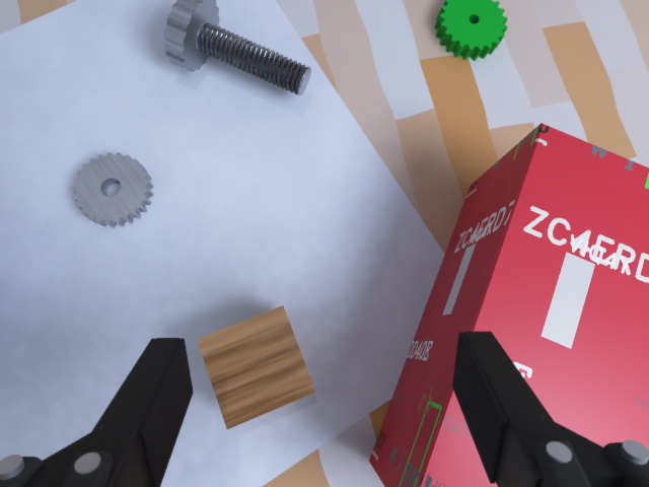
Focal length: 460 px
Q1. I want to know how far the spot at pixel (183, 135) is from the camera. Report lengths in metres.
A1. 0.248

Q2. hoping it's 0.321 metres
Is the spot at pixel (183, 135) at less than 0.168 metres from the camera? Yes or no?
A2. no

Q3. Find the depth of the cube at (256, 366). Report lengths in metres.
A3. 0.189

